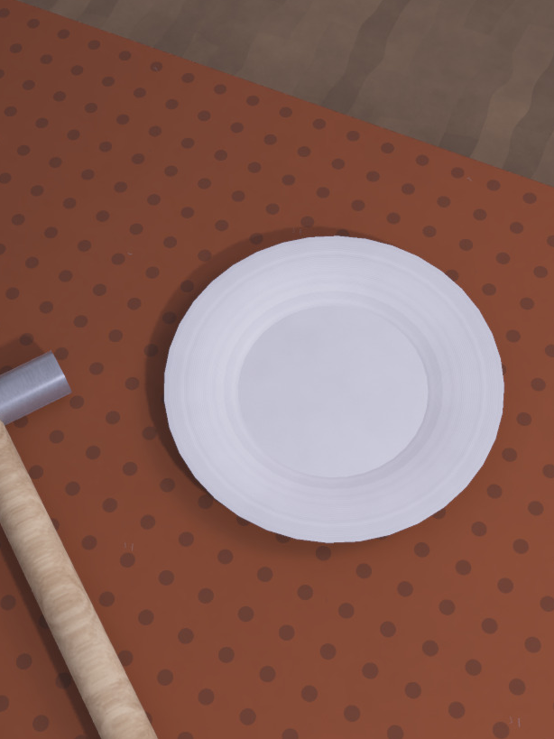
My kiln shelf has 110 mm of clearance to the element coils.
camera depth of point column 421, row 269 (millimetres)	695
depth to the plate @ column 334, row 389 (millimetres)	674
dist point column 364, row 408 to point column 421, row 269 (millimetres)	93
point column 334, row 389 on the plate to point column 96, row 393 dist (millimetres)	139
